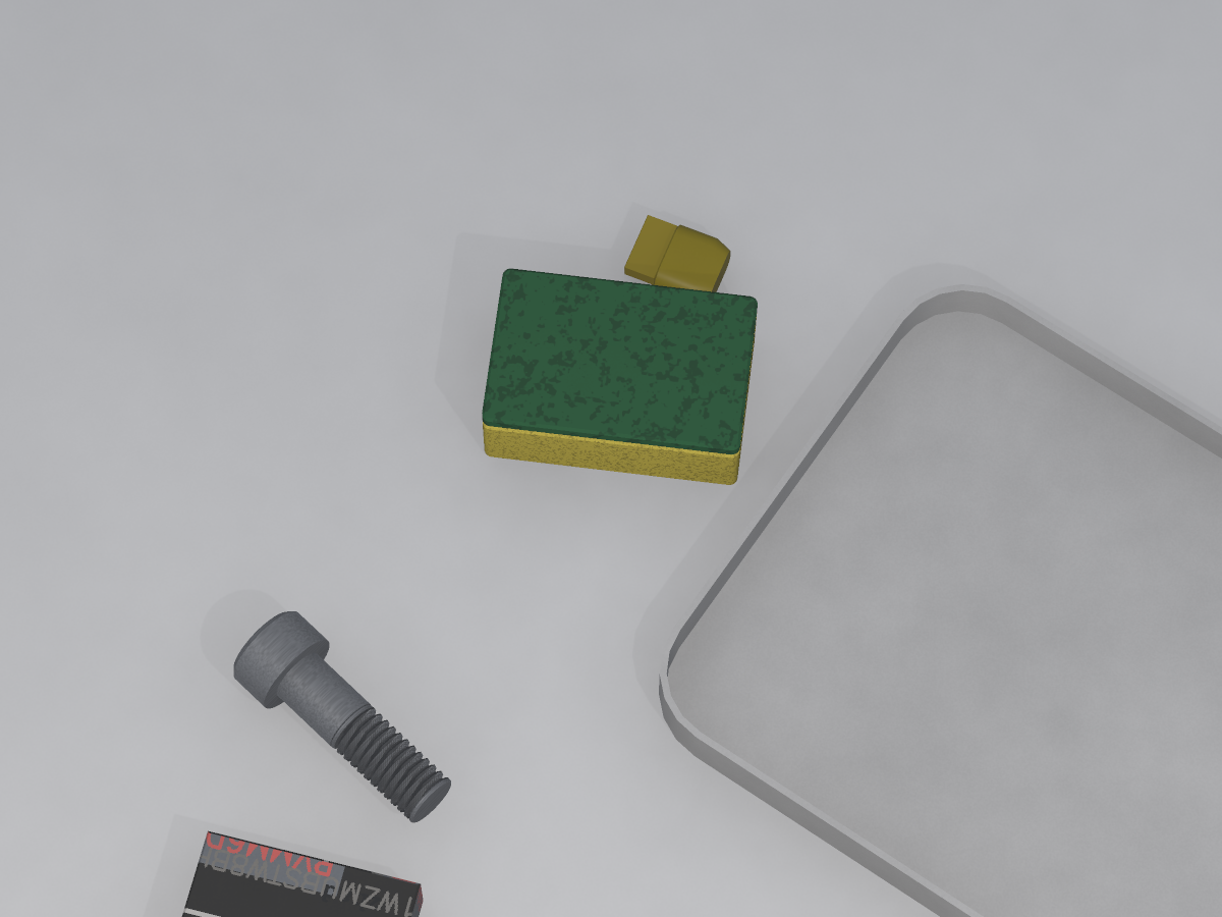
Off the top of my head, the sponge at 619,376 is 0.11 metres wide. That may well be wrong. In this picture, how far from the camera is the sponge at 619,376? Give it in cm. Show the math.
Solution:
True size ≈ 8.9 cm
Opposite edges: (490, 361), (748, 391)
Apparent size = √((748 - 490)² + (391 - 361)²) = 260 px
Focal length ≈ 4160 px
Depth = focal length × true size / apparent size = 4160 × 8.9 / 260 = 142.4 cm
